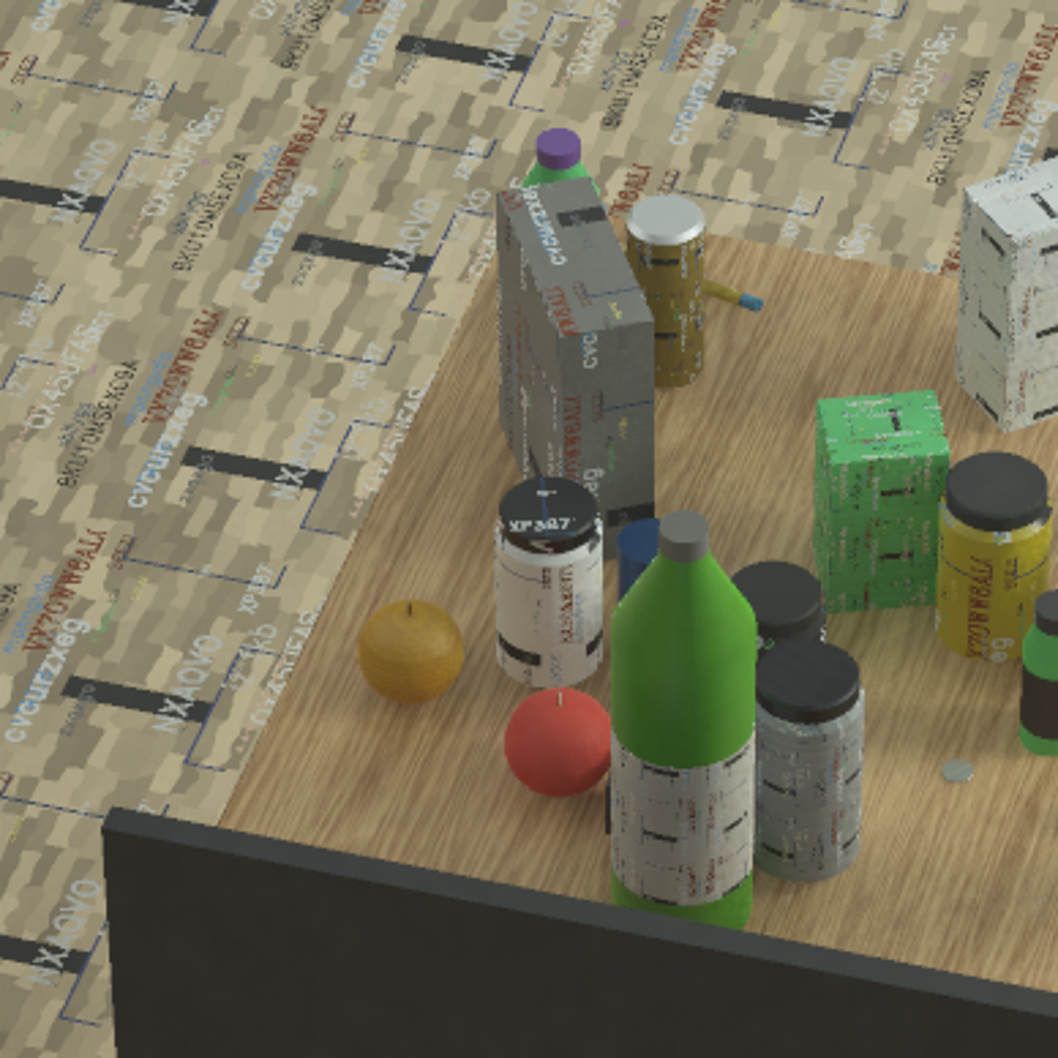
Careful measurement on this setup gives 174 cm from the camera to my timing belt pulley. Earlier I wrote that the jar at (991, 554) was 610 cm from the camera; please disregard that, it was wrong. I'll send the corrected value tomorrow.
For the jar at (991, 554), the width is 7 cm.
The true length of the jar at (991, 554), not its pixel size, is 14 cm.
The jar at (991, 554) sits 463 cm from the camera.
